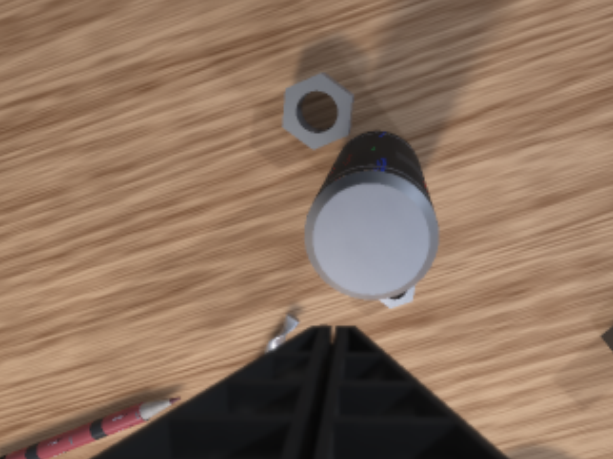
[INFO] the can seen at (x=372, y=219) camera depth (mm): 206
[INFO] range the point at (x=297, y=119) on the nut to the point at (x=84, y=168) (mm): 145
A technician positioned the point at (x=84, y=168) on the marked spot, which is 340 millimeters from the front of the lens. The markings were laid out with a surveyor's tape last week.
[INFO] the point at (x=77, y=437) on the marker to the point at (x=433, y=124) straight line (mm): 300
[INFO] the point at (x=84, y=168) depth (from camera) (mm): 340
